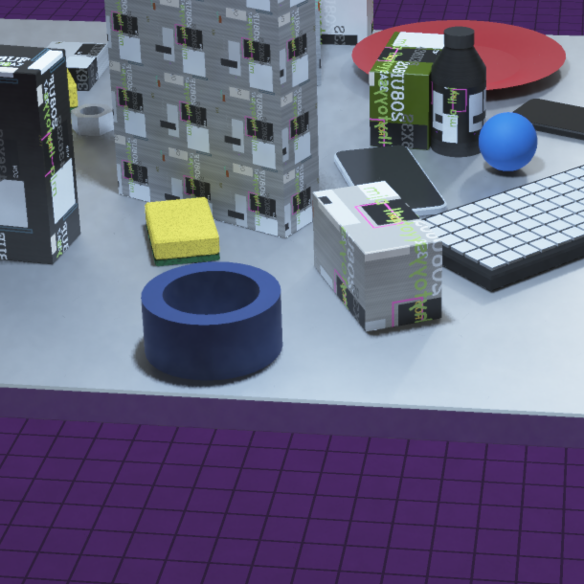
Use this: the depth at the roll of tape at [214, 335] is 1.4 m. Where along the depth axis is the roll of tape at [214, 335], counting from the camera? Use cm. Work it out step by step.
Depth ~ 140.0 cm, as given
There's nothing to calculate: the depth is 140.0 cm.
